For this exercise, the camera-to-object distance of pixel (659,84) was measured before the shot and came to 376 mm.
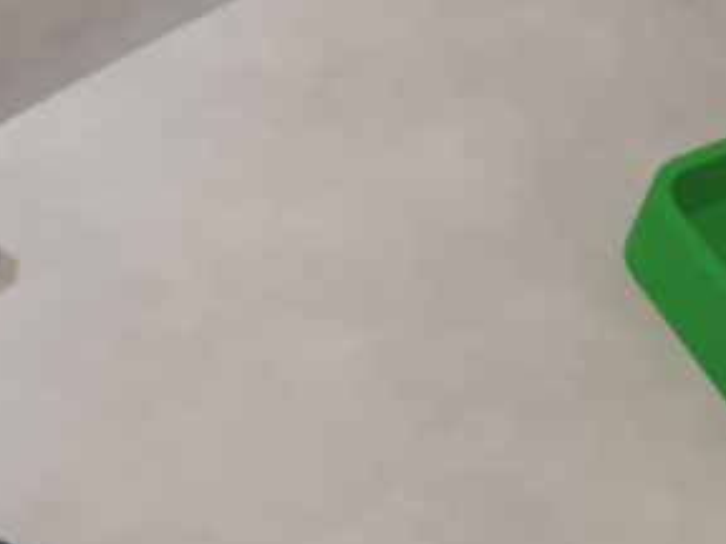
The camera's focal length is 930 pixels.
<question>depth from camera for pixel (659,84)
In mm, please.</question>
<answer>376 millimetres</answer>
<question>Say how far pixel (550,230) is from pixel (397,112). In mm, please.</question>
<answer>78 millimetres</answer>
